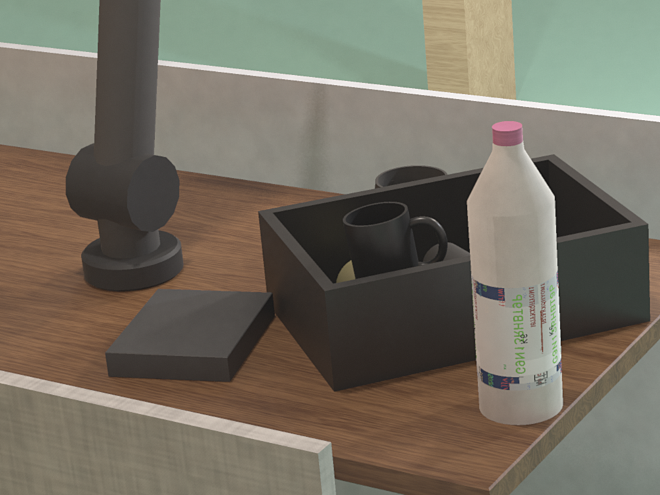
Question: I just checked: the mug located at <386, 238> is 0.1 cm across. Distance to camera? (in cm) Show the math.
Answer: 0.1 cm can't be right, so I'll go by the picture.
Actual size ~ 10.4 cm
Edge pixels: (348, 244), (440, 225)
Size in pixels = sqrt((440 - 348)**2 + (244 - 225)**2) = 94 px
Focal length ~ 1930 px
Depth = focal length * actual size / size in pixels = 1930 * 10.4 / 94 = 213.5 cm
